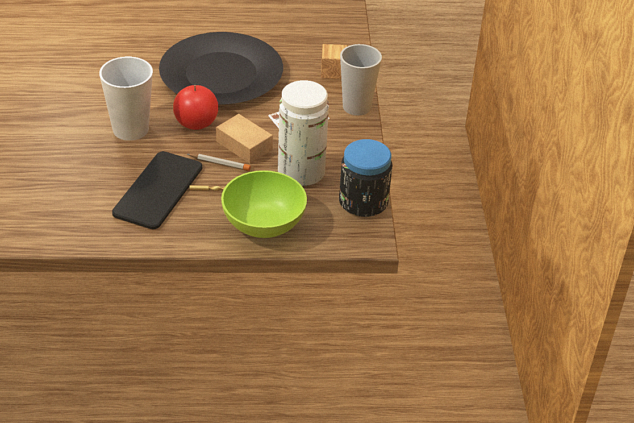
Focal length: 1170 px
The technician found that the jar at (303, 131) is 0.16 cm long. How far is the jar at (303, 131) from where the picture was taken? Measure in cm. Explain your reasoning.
0.16 cm can't be right, so I'll go by the picture.
Actual span ≈ 15.9 cm
Edges: (300, 184), (305, 80)
Apparent span = √((305 - 300)² + (184 - 80)²) = 104 px
Depth = focal length · actual span / apparent span = 1170 · 15.9 / 104 = 178.9 cm
